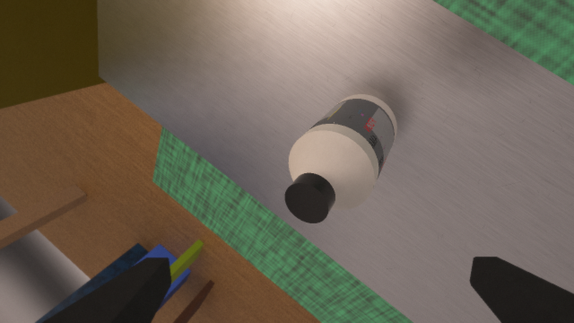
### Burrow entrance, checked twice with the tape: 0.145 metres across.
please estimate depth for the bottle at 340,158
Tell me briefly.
Close to 0.186 metres.

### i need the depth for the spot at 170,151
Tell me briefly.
Roughly 0.444 metres.

